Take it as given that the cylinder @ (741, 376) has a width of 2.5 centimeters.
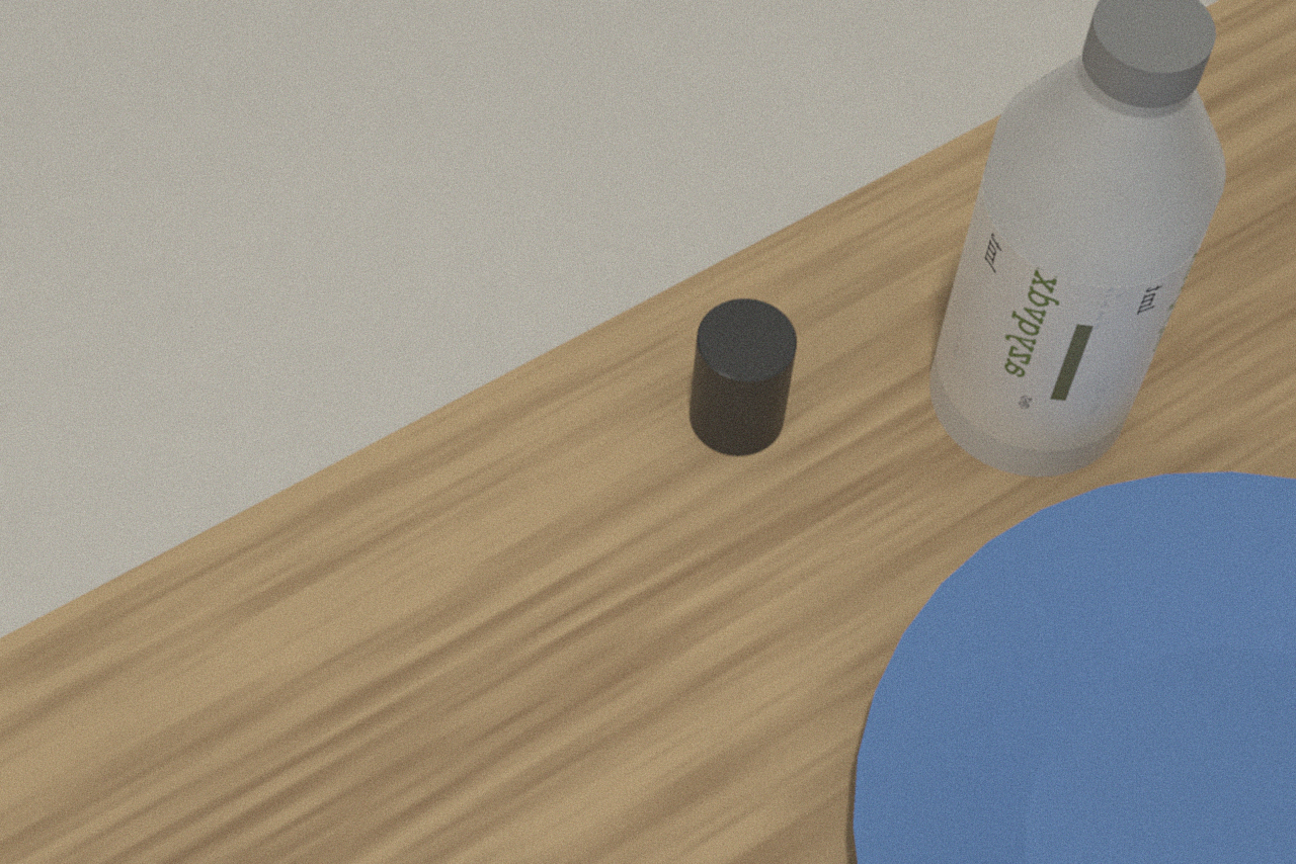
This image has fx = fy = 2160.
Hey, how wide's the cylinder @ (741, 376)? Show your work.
Physical size ~ 2.5 cm (as stated)
Answer: 2.5 cm
